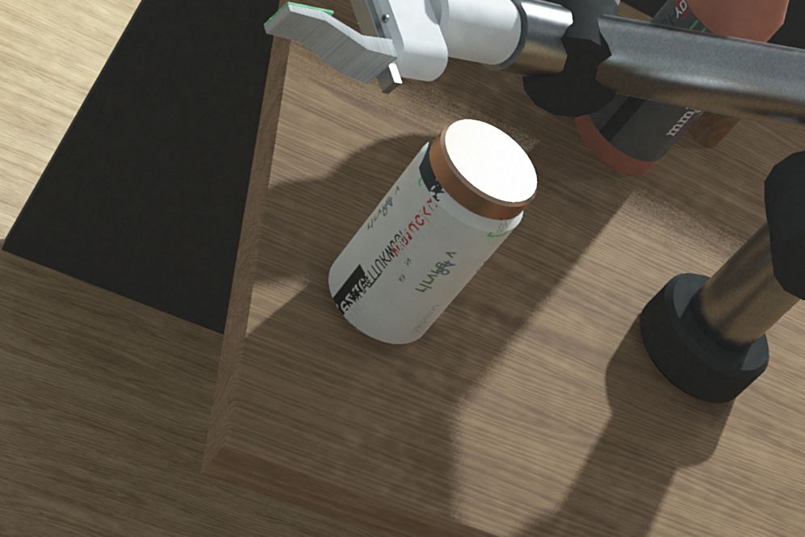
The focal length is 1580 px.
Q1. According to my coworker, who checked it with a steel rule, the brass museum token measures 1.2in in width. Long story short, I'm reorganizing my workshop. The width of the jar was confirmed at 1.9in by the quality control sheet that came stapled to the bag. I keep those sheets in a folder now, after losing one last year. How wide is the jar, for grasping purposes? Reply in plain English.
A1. Based on your figure, 1.9in.

